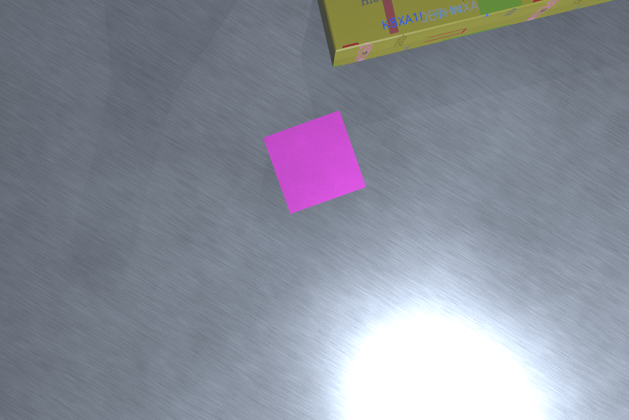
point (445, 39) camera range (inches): 11.2
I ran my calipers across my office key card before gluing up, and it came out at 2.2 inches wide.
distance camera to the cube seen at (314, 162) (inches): 9.8
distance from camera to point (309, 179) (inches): 9.8
